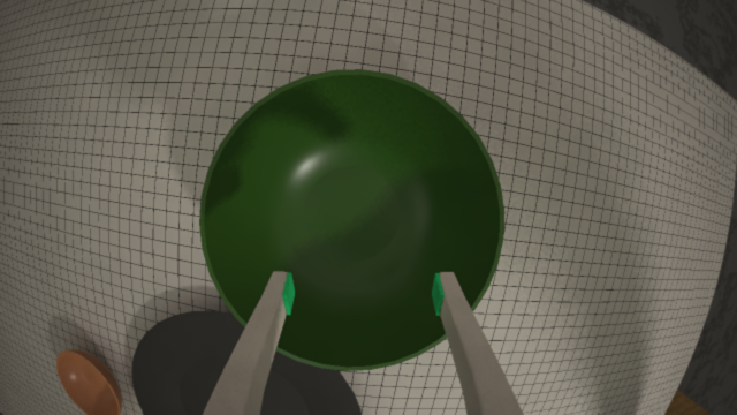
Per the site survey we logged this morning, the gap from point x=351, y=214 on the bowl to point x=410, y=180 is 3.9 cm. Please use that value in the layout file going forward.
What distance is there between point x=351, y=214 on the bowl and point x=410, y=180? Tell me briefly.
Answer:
The distance from point x=351, y=214 on the bowl to point x=410, y=180 is 3.9 cm.
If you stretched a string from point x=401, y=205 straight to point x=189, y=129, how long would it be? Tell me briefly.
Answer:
The vector from point x=401, y=205 to point x=189, y=129 has a length of 13.9 cm.
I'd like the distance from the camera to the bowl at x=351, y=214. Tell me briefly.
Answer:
The z-distance from the camera to the bowl at x=351, y=214 is 19.3 cm.
